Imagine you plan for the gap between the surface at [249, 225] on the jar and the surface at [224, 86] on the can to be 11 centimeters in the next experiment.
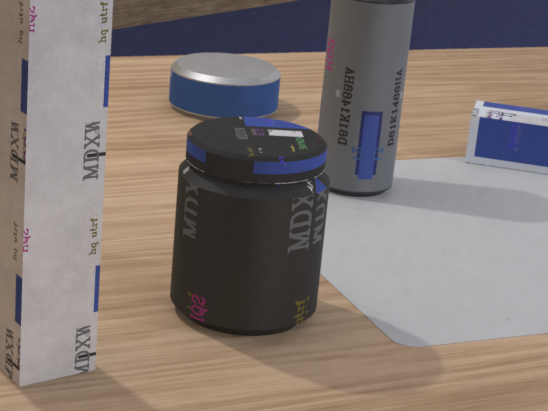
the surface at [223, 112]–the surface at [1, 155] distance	44.2 centimeters
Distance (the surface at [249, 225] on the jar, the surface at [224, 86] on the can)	37.6 centimeters
